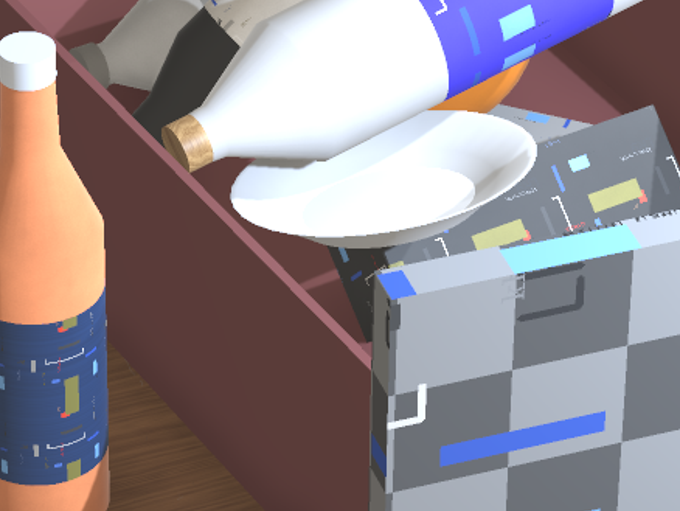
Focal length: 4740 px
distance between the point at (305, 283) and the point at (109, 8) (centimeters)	28
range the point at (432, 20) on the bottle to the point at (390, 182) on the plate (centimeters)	10
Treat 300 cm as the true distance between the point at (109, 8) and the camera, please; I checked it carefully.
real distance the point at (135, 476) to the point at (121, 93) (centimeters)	37
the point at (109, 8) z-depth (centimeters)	300
